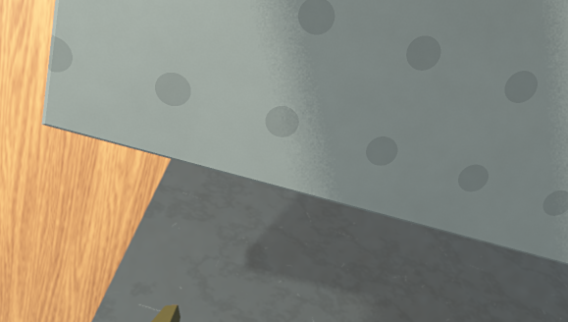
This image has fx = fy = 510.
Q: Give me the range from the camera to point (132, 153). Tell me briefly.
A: Point (132, 153) sits about 1.241 m away.
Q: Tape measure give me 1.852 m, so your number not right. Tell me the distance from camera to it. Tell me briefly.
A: That's given as 1.852 m.
